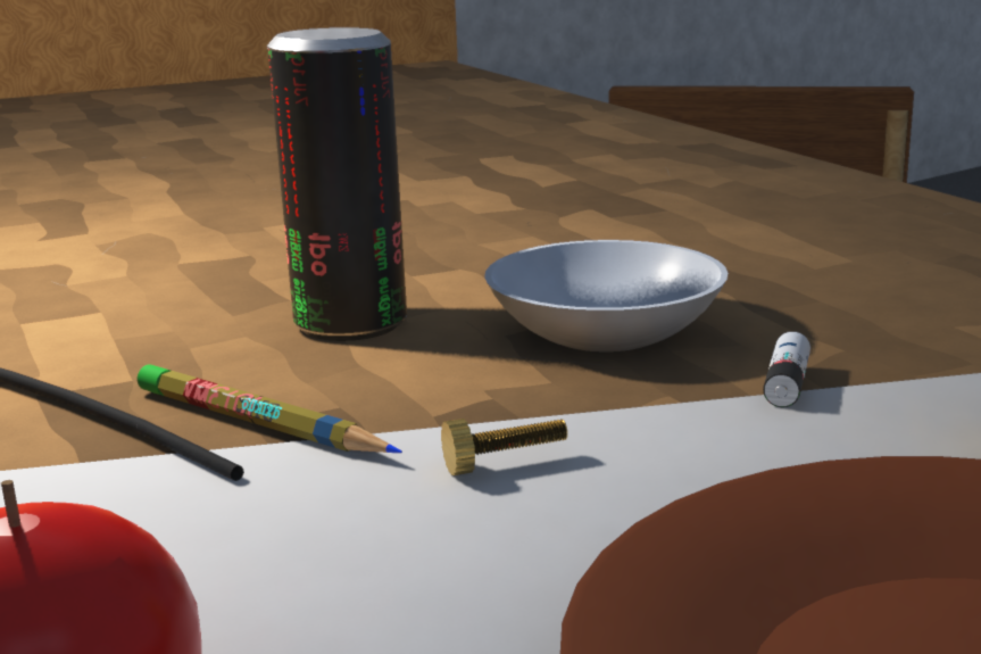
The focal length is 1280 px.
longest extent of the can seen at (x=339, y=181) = 13.6 centimeters
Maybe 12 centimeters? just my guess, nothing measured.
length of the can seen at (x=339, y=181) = 13.6 centimeters
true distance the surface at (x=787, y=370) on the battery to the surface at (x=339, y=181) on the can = 20.8 centimeters
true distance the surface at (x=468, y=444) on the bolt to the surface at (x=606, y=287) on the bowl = 20.1 centimeters
